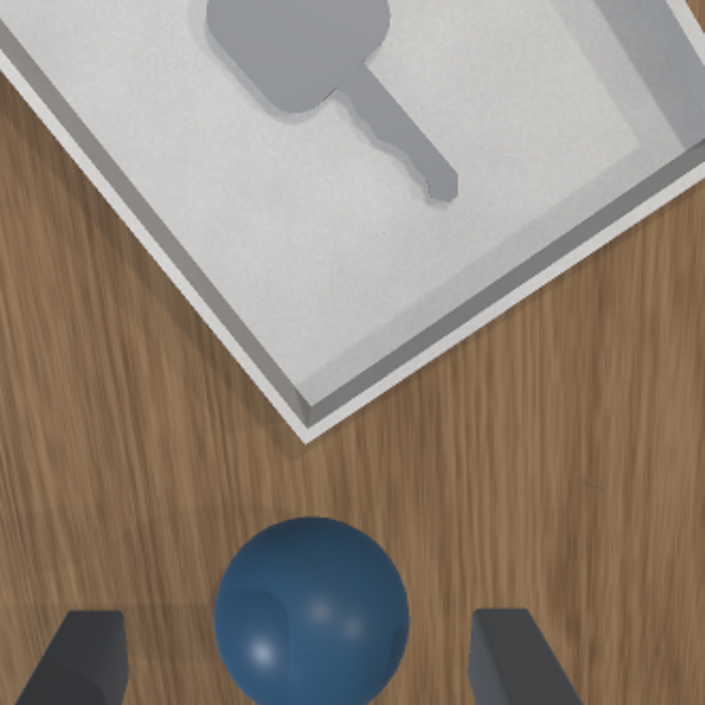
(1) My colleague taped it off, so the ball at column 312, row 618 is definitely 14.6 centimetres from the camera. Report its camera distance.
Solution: 14.6 centimetres
